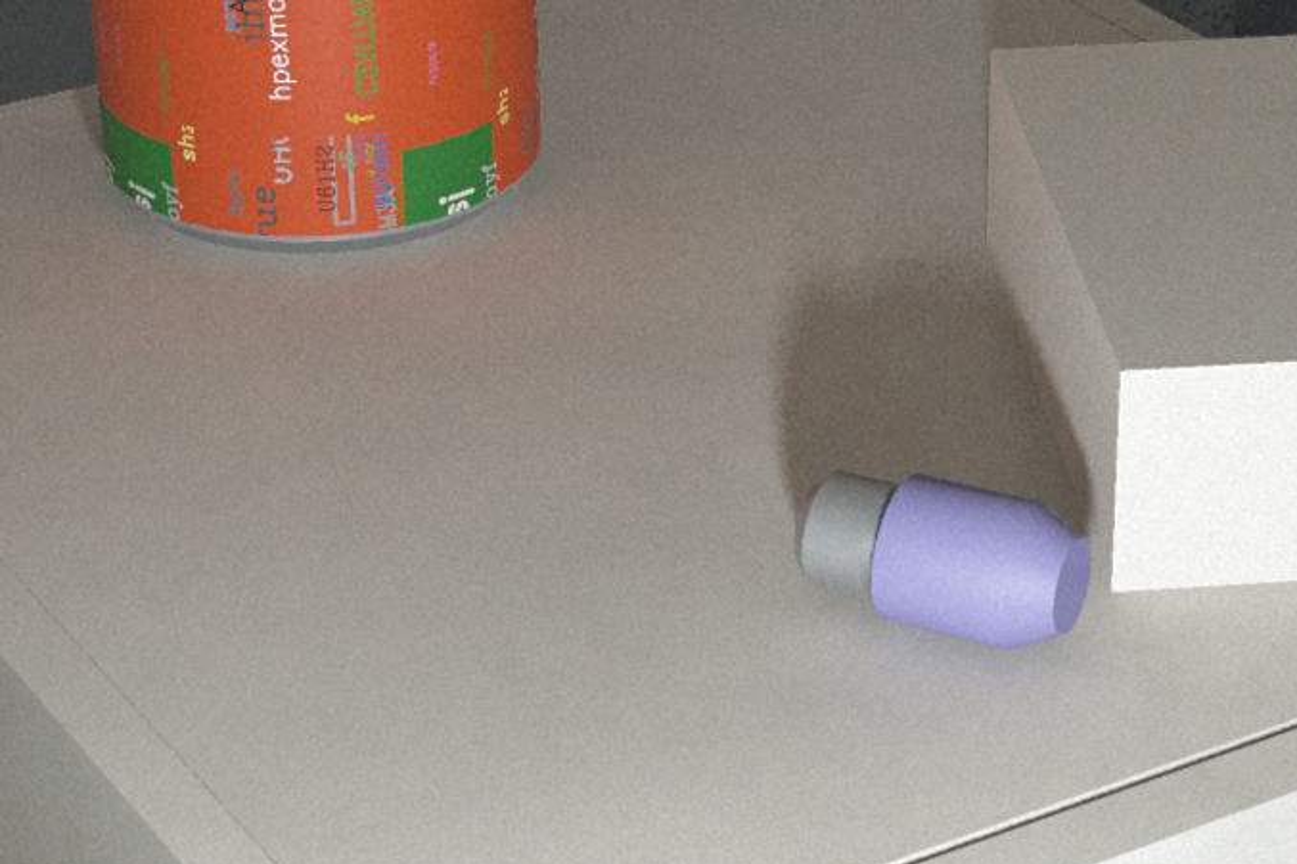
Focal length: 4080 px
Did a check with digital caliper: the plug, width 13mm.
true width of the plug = 13mm.
